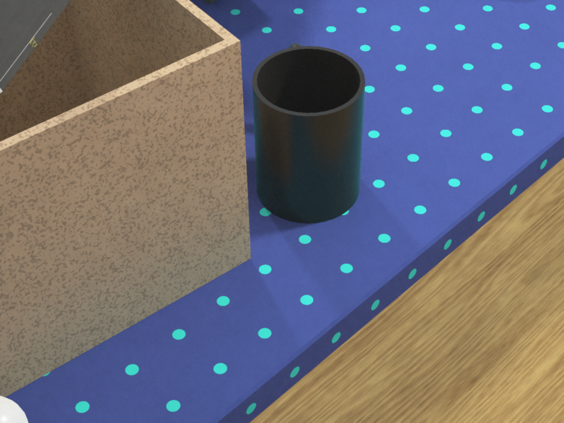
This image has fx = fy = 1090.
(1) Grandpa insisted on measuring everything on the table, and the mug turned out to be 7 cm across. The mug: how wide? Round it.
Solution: 7 cm
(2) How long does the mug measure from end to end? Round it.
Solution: 12 cm
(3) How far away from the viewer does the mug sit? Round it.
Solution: 69 cm
